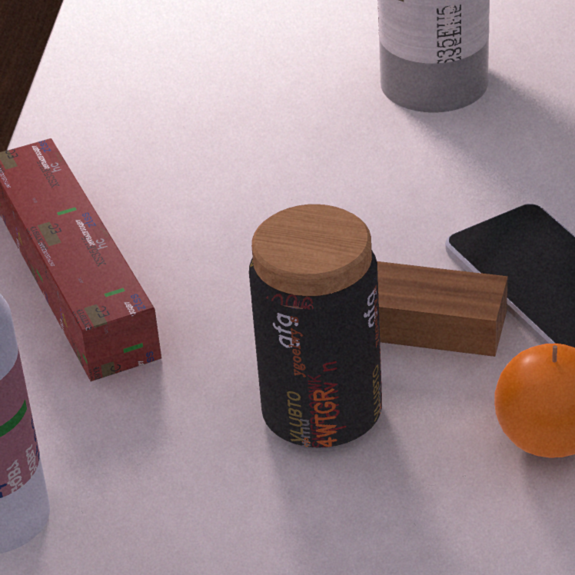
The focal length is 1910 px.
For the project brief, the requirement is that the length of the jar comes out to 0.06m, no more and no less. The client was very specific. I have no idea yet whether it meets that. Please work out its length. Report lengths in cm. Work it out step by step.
Distance from the camera ≈ 104.5 cm
Edges: (309, 205), (322, 446)
Size in the image = sqrt((322 - 309)^2 + (446 - 205)^2) = 241 px
Actual size = distance from the camera * size in the image / focal length = 104.5 * 241 / 1910 = 13.2 cm
